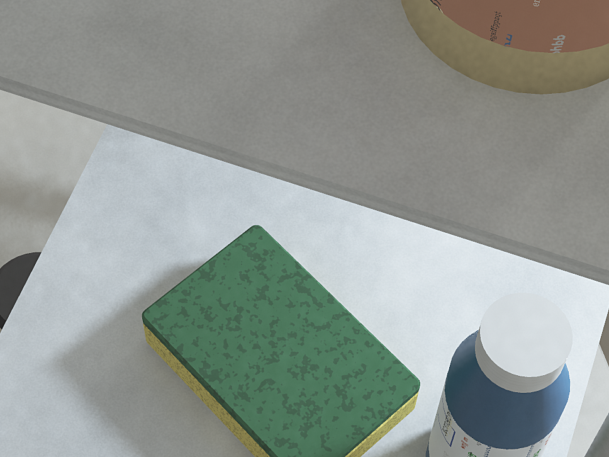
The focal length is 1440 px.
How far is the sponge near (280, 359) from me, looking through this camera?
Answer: 22.2 inches
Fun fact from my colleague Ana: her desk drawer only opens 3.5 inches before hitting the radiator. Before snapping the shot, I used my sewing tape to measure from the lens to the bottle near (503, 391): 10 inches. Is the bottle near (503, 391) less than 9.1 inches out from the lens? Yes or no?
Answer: no
